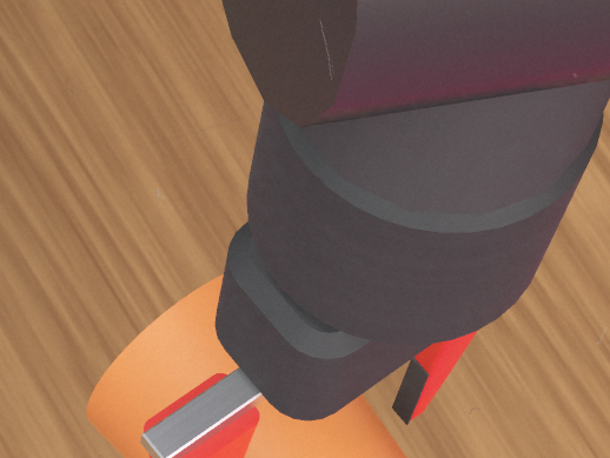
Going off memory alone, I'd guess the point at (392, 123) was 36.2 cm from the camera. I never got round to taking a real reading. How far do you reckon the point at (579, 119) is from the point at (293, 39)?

6.7 cm

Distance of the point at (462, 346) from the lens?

56.9 cm

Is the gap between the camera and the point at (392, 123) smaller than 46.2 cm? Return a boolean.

true

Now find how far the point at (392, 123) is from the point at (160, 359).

22.4 cm

